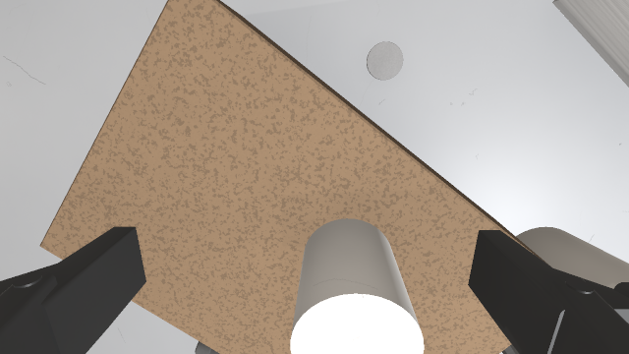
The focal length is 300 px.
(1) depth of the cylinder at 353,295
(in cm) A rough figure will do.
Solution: 7cm
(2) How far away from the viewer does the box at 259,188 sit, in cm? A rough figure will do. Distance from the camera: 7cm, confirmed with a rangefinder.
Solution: 7cm
